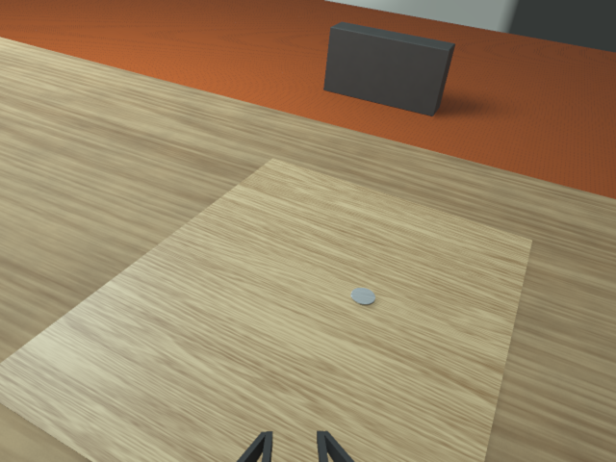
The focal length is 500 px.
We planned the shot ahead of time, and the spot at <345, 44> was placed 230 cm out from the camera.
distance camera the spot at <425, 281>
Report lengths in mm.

It's 431 millimetres away.

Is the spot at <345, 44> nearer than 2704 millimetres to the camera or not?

yes

